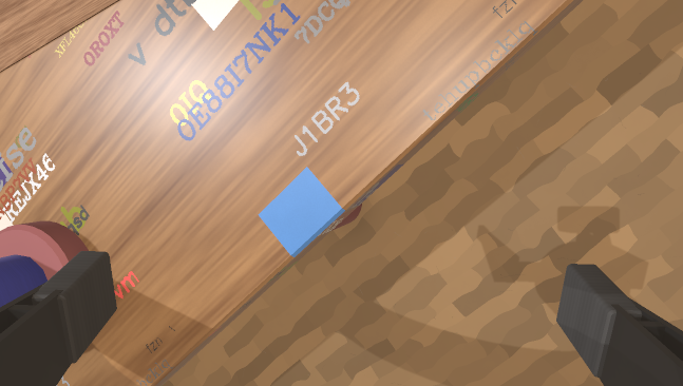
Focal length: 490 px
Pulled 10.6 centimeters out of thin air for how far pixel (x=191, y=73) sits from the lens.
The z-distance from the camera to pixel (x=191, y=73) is 29.8 centimeters.
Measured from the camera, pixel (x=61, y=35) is 32.8 centimeters away.
